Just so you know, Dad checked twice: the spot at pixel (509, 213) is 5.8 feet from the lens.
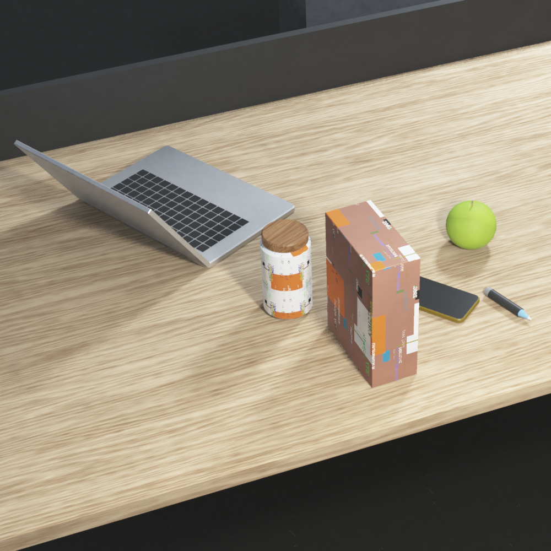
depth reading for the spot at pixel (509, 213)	5.8 feet
